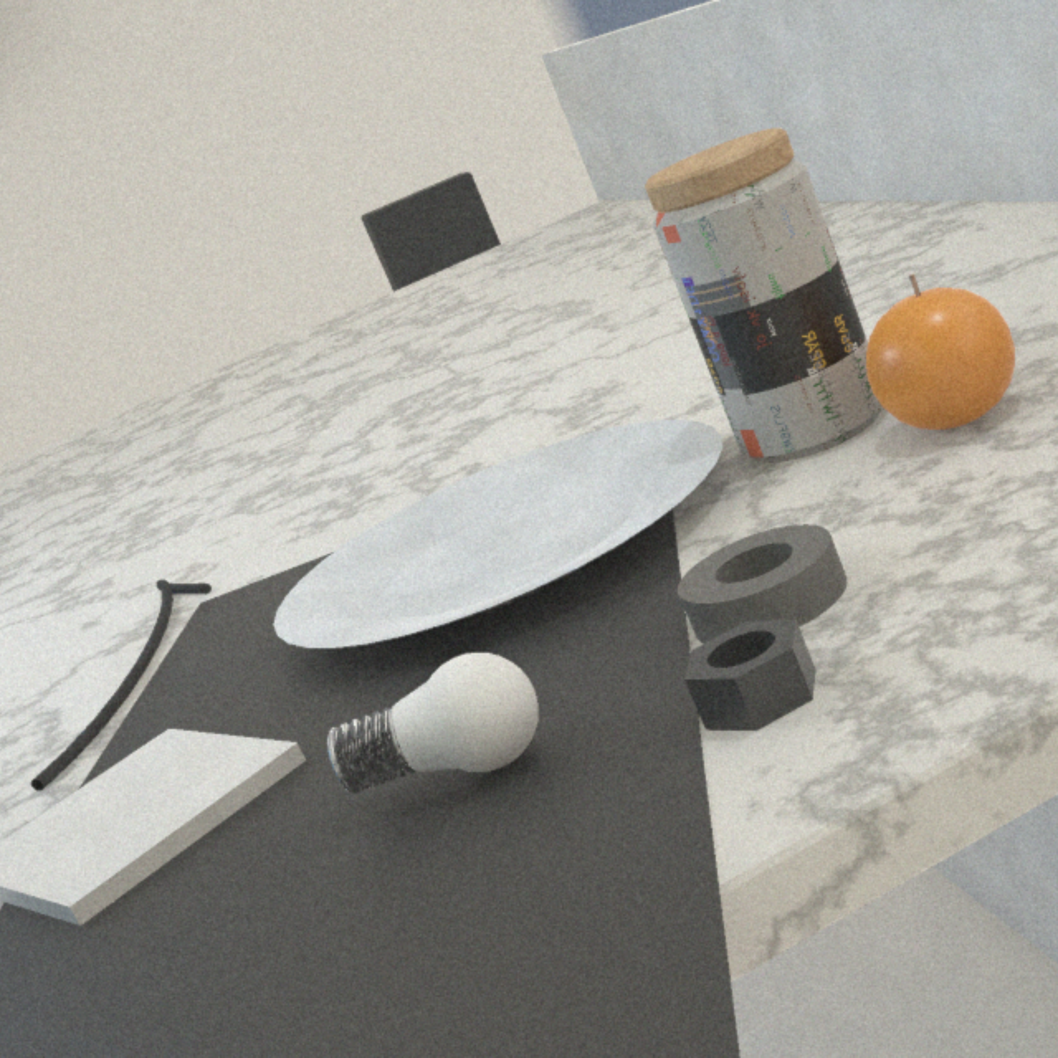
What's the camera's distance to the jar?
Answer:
Approximately 76.4 cm.
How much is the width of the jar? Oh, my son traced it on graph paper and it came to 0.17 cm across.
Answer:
It looks closer to 7.5 cm, so I'd double-check that 0.17 cm.
